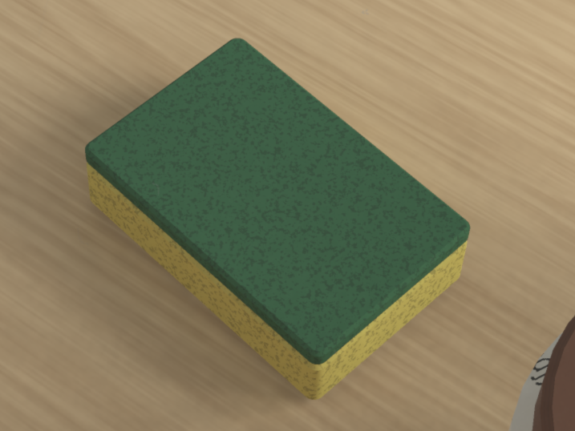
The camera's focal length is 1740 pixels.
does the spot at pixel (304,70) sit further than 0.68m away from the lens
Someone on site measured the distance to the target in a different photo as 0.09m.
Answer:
no
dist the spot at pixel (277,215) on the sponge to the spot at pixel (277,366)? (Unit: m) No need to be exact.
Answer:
0.04m
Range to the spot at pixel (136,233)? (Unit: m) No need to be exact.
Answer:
0.47m
